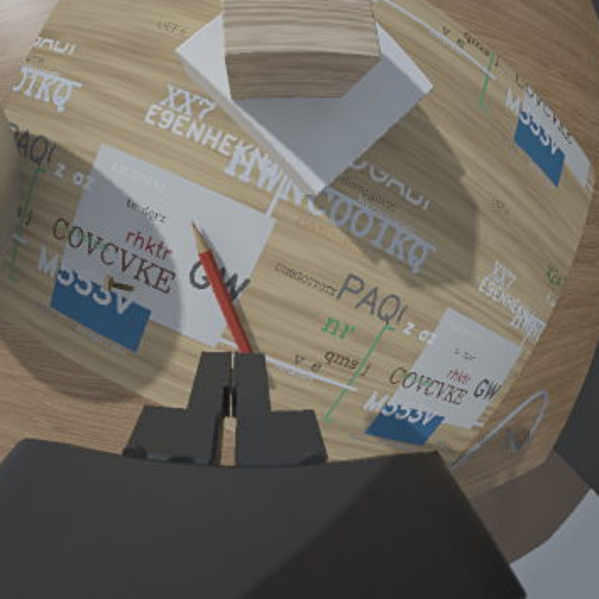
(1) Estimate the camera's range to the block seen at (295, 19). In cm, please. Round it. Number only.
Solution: 7
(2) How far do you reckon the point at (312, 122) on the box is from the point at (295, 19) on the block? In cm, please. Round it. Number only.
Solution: 6
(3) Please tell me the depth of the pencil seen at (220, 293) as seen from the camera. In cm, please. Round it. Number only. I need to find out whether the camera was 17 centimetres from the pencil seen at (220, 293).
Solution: 18
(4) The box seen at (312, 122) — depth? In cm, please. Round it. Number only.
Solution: 13
